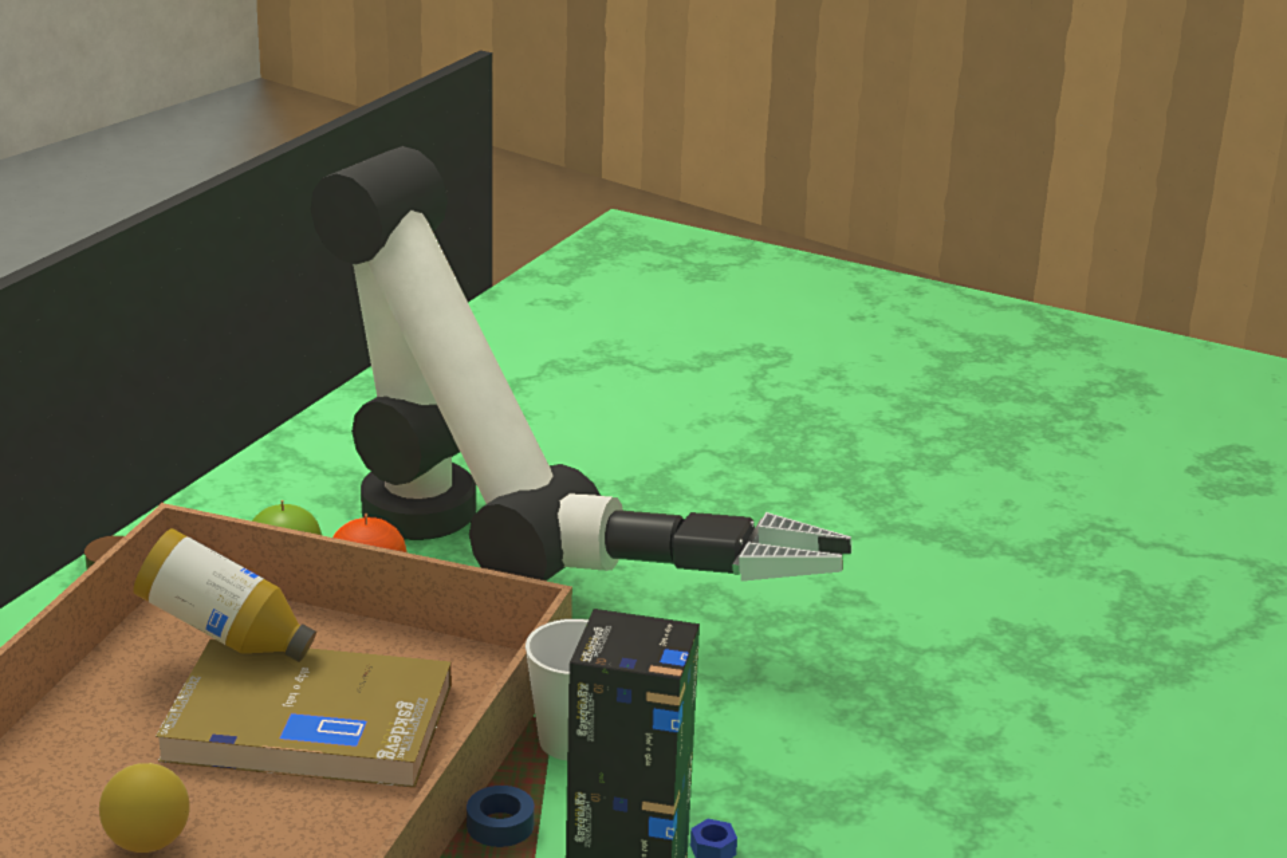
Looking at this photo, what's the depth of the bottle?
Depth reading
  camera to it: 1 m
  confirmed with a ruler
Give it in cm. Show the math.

Distance from the camera = 100.0 cm, as given
So the depth is 100.0 cm.
